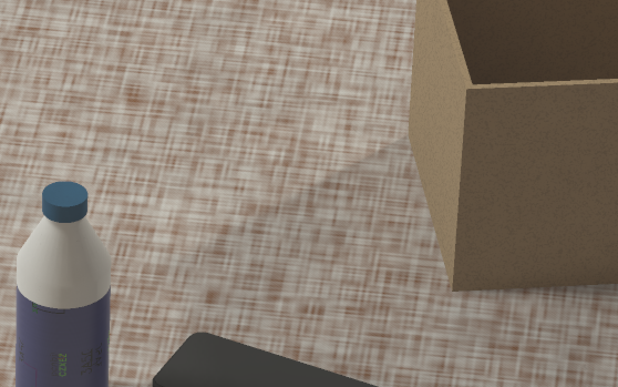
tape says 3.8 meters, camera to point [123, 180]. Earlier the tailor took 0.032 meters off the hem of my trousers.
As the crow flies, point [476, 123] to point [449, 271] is 0.15 meters.
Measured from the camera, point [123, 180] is 3.8 meters away.
